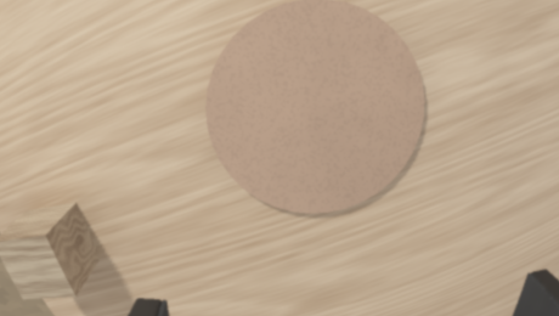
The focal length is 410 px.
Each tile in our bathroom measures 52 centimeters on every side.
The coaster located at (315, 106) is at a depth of 18 centimeters.
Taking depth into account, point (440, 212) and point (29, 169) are 22 centimeters apart.
